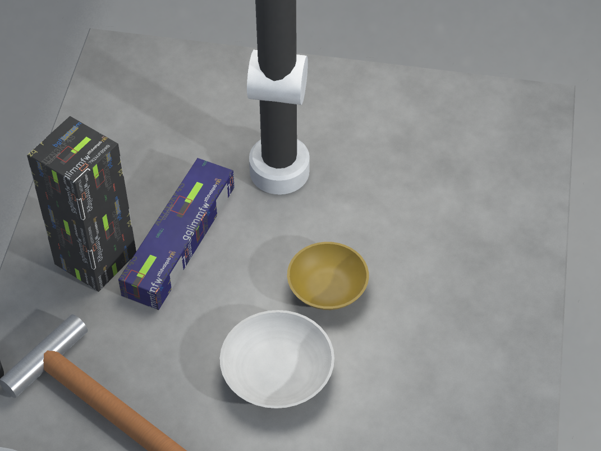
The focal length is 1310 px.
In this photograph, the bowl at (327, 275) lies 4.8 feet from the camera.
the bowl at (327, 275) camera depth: 4.8 feet.
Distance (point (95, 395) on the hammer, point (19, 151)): 4.1 feet.
